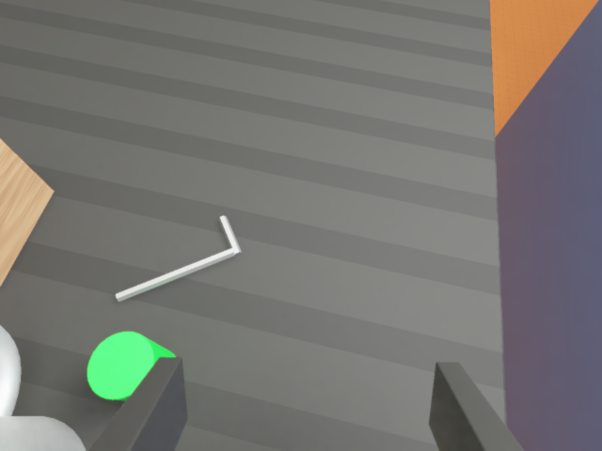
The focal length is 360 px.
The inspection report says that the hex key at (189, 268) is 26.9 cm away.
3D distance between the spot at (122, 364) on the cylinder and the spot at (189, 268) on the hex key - 8.9 cm
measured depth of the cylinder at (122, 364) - 19.1 cm
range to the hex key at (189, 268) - 26.9 cm
